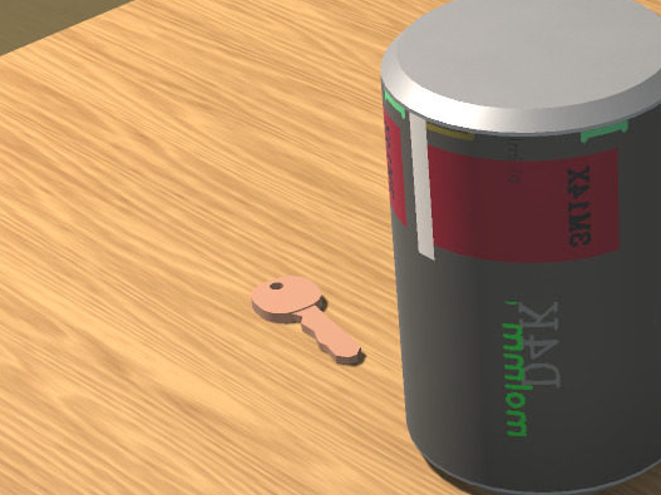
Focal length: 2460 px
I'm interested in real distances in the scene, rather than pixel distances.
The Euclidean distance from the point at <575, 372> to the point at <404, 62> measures 8.5cm.
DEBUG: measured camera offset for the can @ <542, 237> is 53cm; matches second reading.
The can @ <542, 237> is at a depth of 53cm.
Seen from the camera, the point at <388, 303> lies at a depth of 64.9cm.
